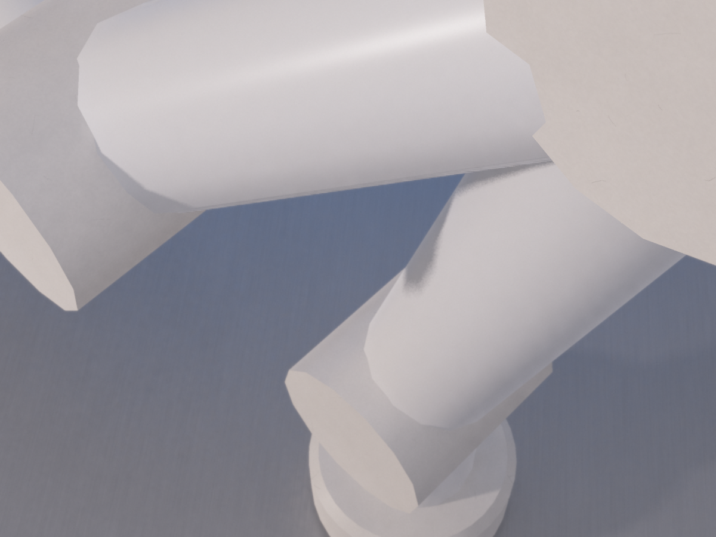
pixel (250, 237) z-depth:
55.1 cm.
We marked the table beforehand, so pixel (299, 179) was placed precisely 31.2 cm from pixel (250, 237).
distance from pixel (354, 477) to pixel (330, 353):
5.7 cm.
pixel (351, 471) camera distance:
38.9 cm.
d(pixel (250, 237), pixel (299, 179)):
31.2 cm.
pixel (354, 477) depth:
39.2 cm.
